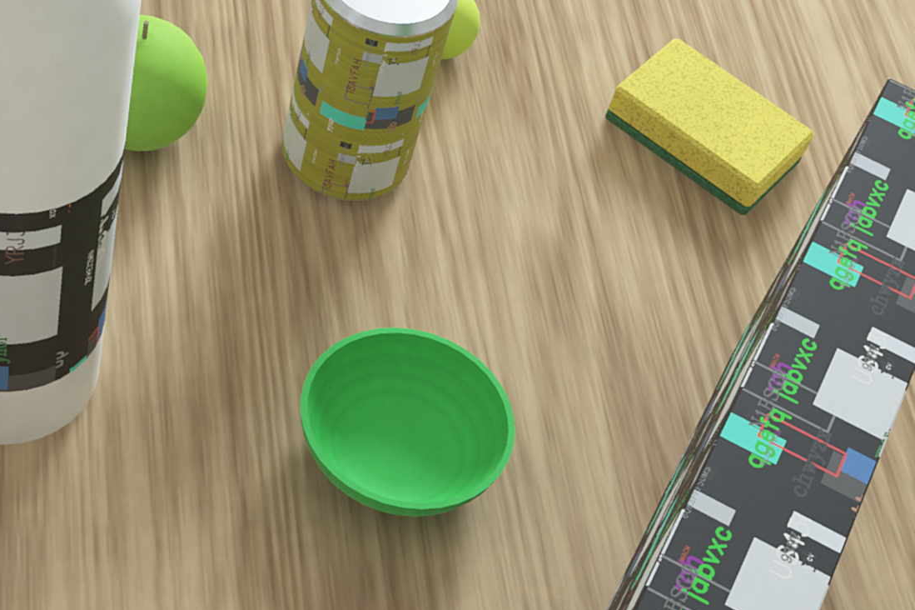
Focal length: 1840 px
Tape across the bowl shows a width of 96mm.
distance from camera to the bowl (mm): 844
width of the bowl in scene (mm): 96
